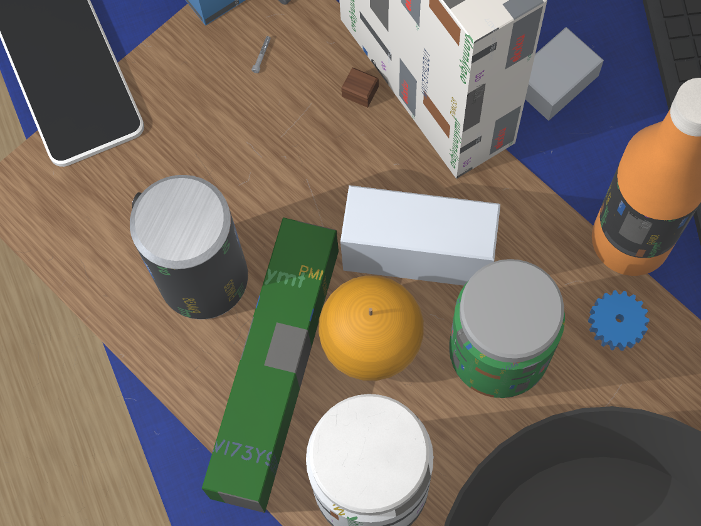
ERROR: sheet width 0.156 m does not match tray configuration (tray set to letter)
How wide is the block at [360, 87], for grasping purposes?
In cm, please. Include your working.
Distance ≈ 99.6 cm
Edge pixels: (345, 80), (374, 93)
Apparent size = √((374 - 345)² + (93 - 80)²) = 32 px
Focal length ≈ 1300 px
True size = distance × apparent size / focal length = 99.6 × 32 / 1300 = 2.5 cm
